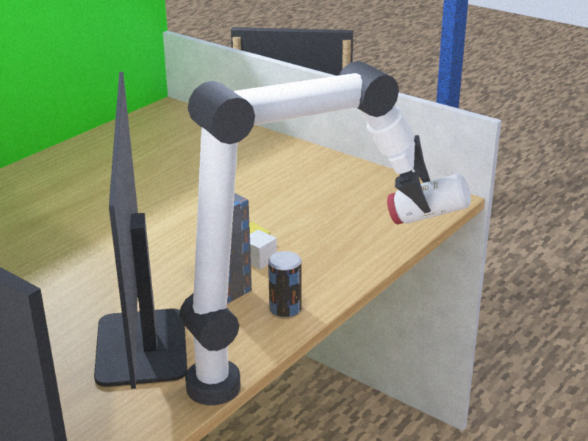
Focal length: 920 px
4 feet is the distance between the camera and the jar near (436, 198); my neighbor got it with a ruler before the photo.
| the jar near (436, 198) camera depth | 4 feet |
